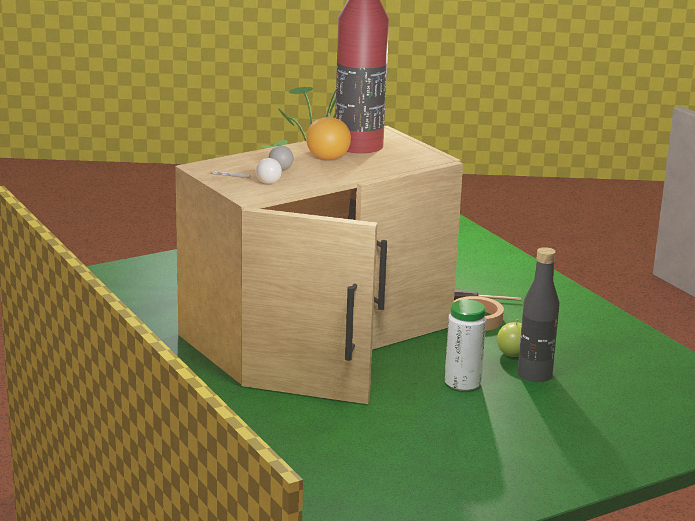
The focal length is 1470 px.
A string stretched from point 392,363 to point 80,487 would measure 0.6 metres.
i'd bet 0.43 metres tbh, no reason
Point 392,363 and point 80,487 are 0.6 metres apart.
